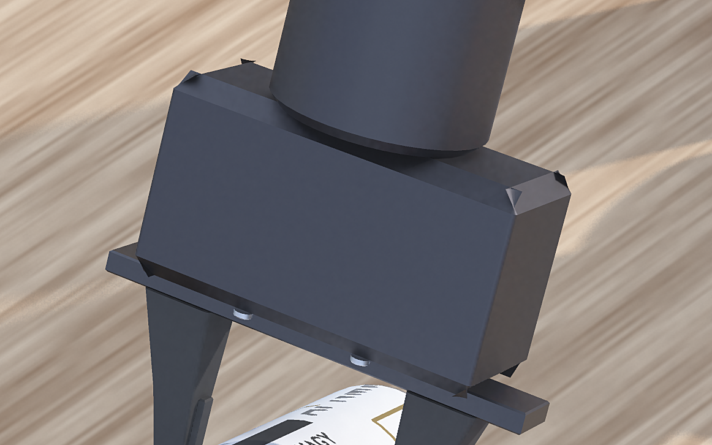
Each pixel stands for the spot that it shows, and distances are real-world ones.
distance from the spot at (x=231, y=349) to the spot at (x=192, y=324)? They're about 253 mm apart.
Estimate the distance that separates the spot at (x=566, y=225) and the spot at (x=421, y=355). Looks like 324 mm.
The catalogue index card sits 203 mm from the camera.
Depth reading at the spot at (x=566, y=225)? That's 1141 mm.
